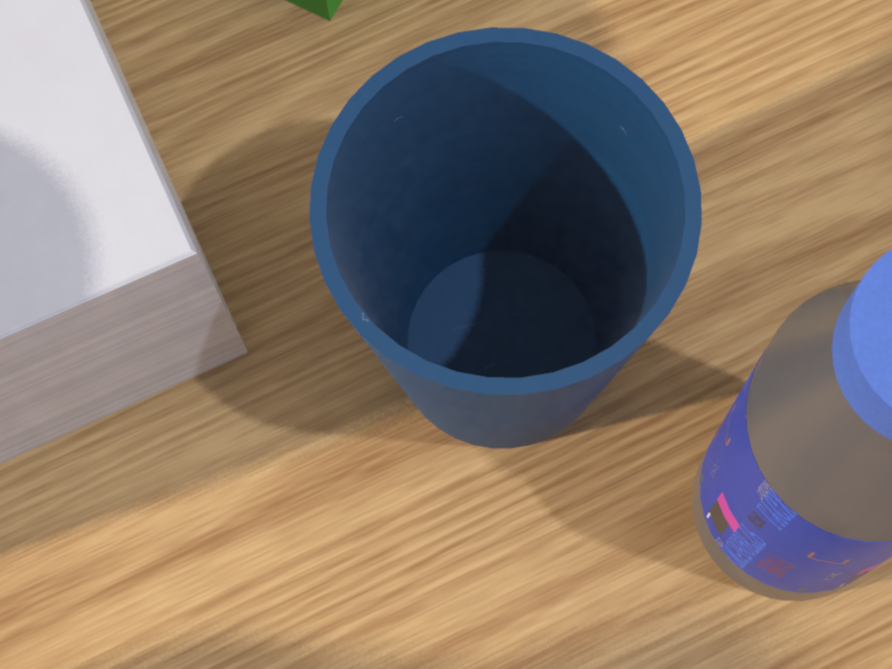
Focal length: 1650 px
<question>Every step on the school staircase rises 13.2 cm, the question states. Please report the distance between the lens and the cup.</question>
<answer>37.3 cm</answer>
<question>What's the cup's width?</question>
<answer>7 cm</answer>
